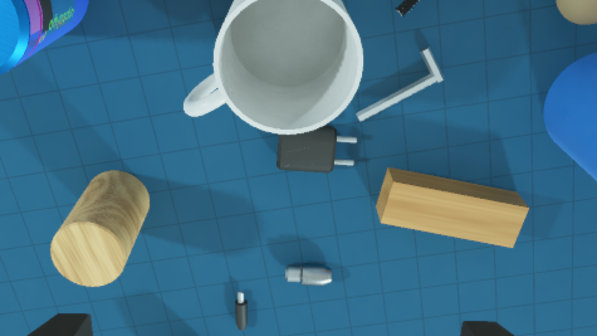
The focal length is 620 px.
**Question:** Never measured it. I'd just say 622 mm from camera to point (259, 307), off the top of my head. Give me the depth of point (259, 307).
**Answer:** 555 mm

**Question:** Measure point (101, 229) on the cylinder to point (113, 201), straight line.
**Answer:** 37 mm

